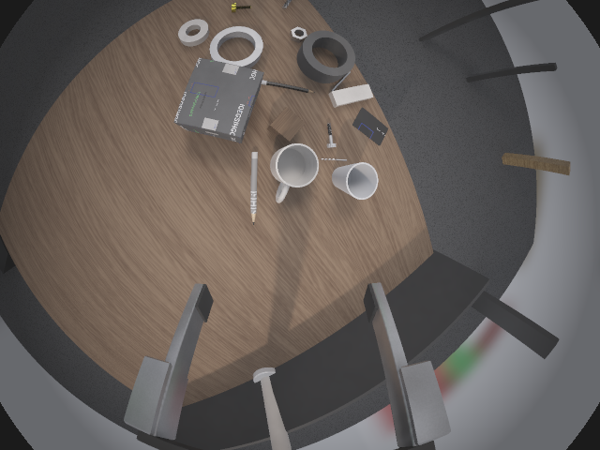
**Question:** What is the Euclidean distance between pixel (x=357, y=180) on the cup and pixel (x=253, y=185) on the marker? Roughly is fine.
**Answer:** 21 cm

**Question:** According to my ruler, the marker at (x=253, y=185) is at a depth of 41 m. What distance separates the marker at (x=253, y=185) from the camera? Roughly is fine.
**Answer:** That 41 m doesn't fit this picture. I'd estimate 41 cm.

